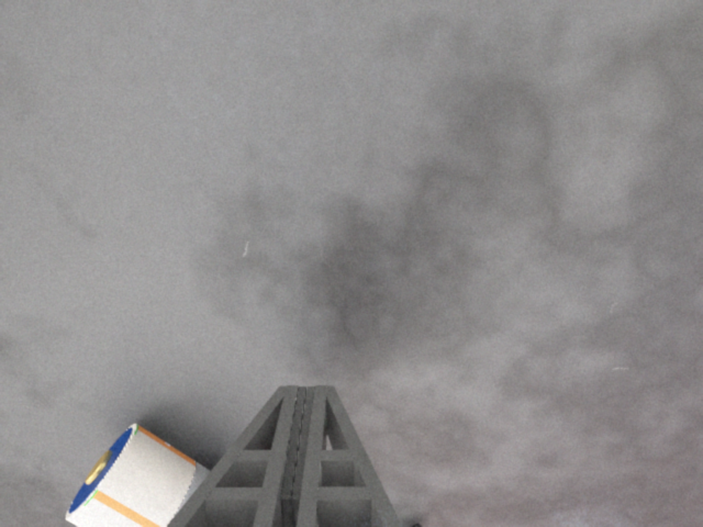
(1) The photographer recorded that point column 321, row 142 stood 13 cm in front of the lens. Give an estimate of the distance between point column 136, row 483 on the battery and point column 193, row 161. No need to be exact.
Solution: Approximately 11 cm.
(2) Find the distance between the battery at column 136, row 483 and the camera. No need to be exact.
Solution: Approximately 17 cm.
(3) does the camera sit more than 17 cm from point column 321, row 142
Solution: No.
